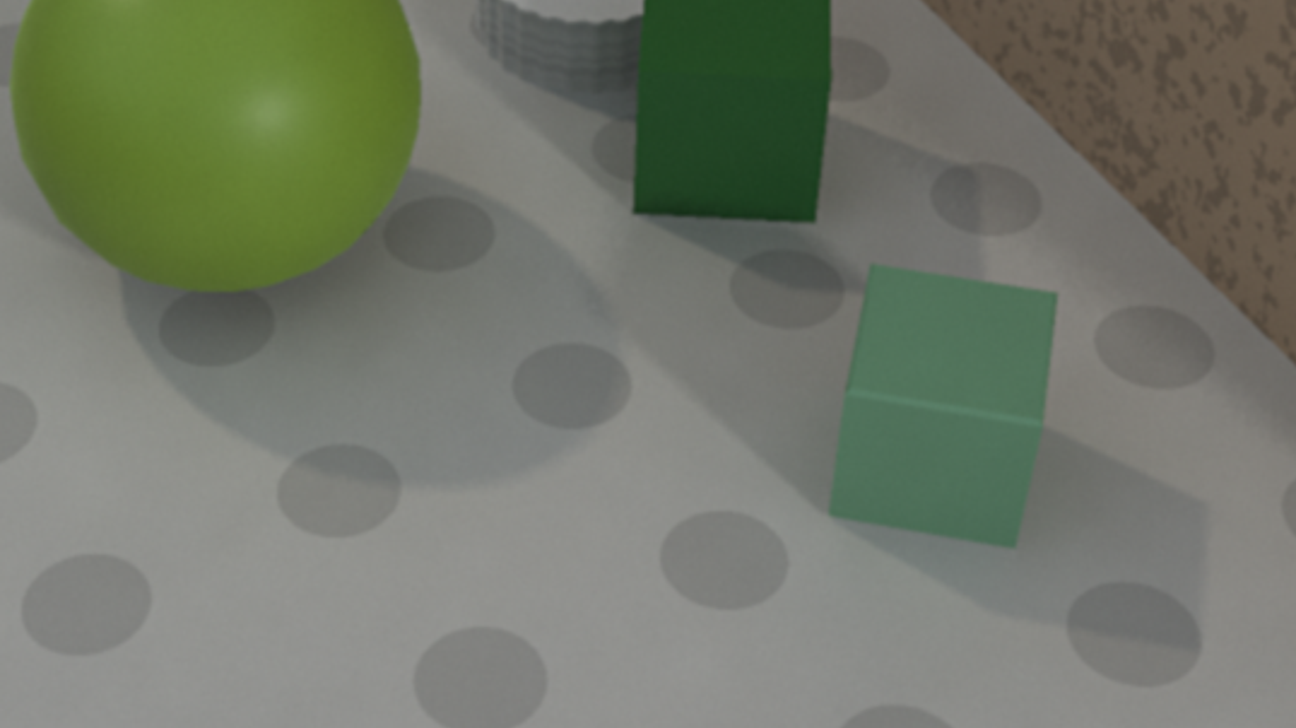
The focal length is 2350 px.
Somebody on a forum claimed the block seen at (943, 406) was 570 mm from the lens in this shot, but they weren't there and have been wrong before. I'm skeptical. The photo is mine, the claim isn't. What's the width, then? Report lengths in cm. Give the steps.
Depth ≈ 31.1 cm
Edge pixels: (845, 389), (1042, 422)
Apparent size = sqrt((1042 - 845)^2 + (422 - 389)^2) = 200 px
Real size = depth * apparent size / focal length = 31.1 * 200 / 2350 = 2.6 cm
